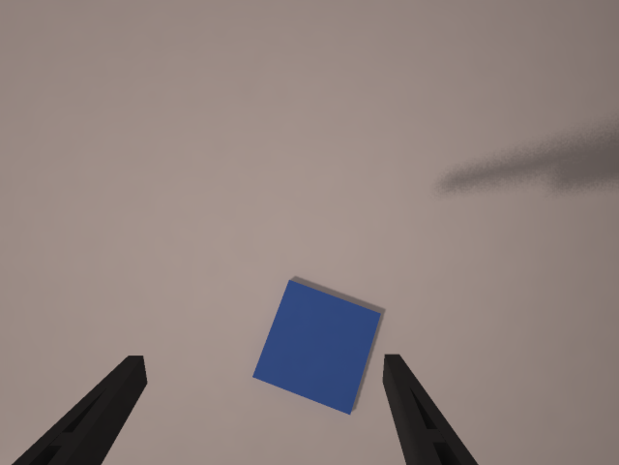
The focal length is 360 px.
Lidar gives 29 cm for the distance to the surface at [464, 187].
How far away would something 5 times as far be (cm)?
145 cm
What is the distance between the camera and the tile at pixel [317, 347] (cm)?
About 25 cm
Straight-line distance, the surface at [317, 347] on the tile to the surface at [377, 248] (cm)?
About 9 cm
